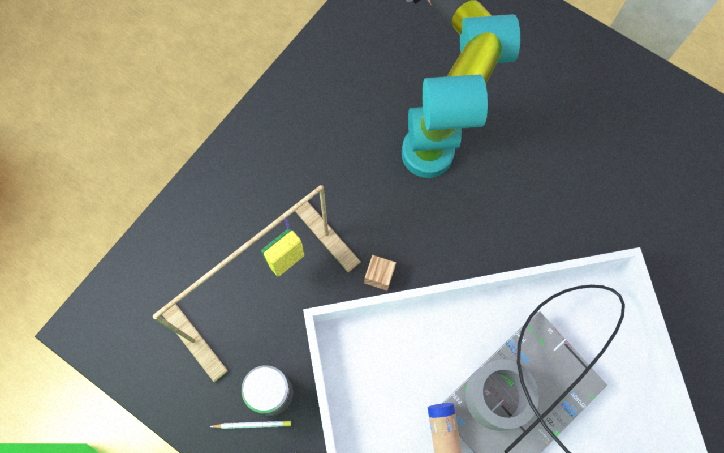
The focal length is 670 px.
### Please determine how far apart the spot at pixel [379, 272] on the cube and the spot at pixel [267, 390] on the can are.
28.5 cm.

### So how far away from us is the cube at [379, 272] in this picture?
119.1 cm.

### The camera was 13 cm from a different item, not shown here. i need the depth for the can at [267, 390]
106.1 cm.

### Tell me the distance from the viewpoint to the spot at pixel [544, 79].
136.6 cm.

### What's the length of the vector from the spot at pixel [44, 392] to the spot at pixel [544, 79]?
152.1 cm.

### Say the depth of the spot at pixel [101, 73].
213.4 cm.

